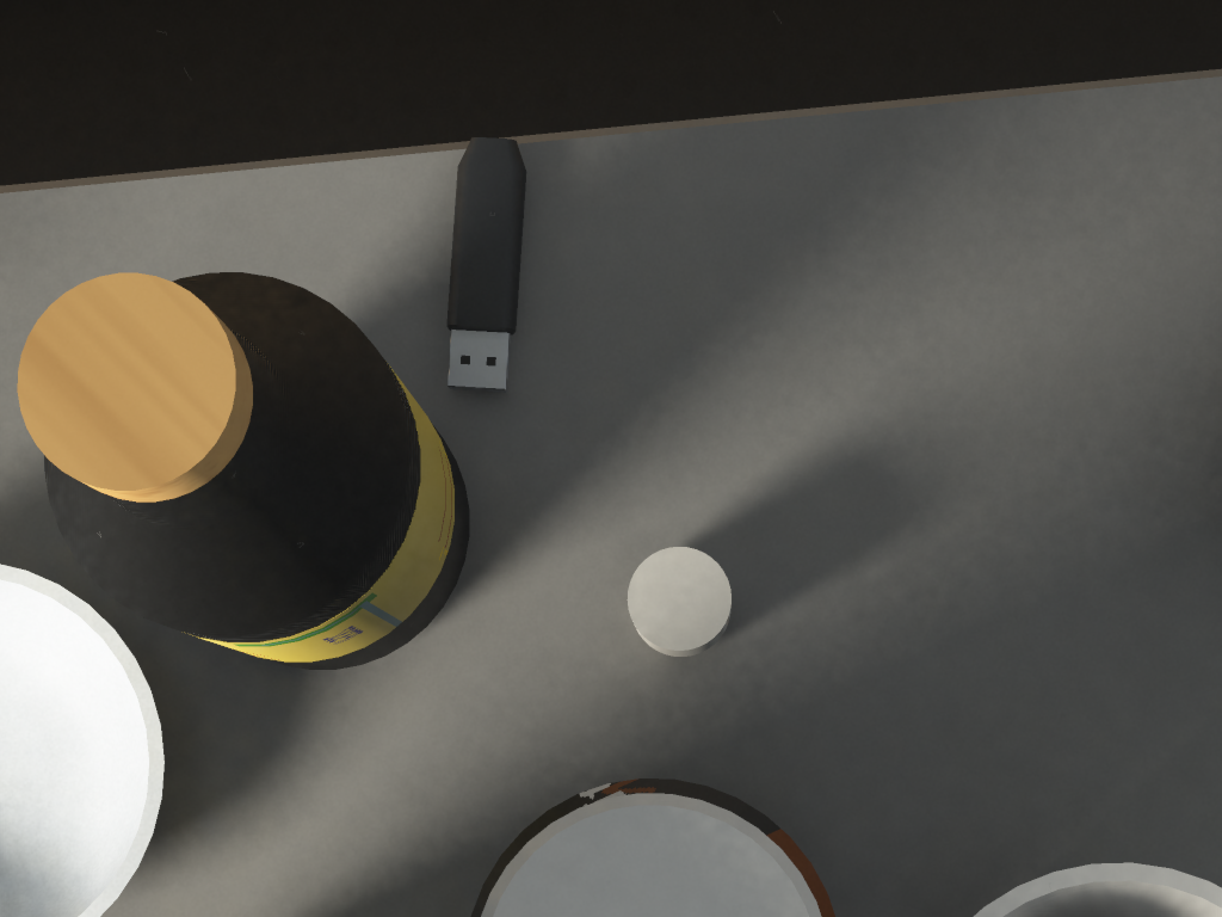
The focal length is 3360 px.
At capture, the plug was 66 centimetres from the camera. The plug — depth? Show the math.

Depth = 66.0 cm (given)
Answer: 66.0 cm
